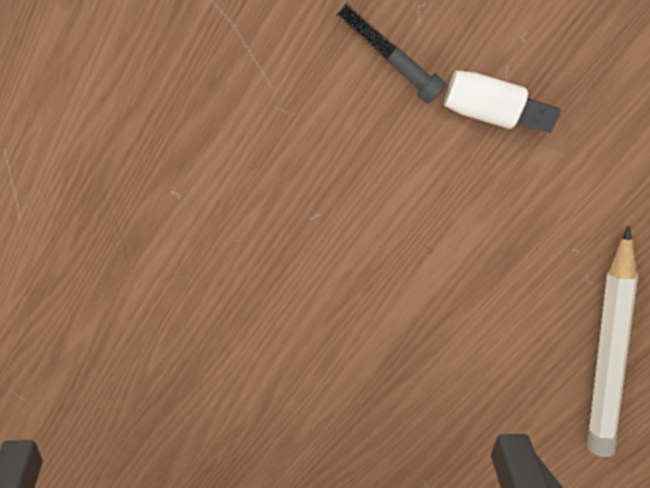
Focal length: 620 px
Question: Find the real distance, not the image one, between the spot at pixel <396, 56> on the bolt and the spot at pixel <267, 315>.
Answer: 11.4 centimeters.

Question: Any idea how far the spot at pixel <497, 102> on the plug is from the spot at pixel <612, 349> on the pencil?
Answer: 10.4 centimeters.

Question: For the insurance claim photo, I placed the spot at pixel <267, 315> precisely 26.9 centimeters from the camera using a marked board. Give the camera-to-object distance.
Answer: 26.9 centimeters.

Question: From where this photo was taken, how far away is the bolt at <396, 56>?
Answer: 21.4 centimeters.

